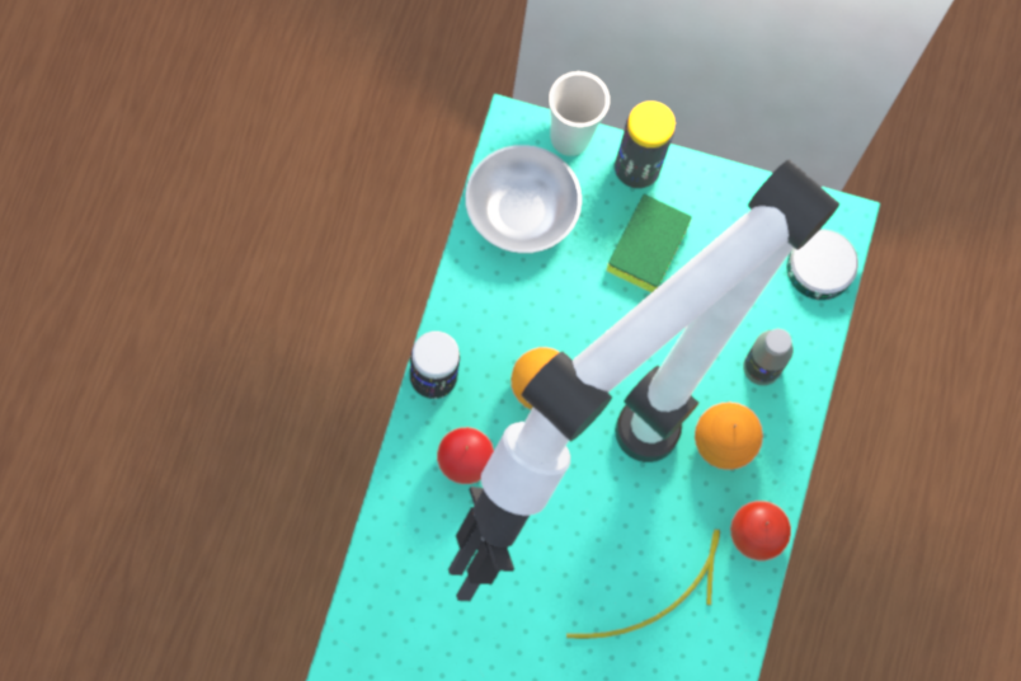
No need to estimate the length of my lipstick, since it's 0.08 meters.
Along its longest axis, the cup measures 0.1 meters.
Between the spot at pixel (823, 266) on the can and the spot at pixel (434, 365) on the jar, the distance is 0.51 meters.
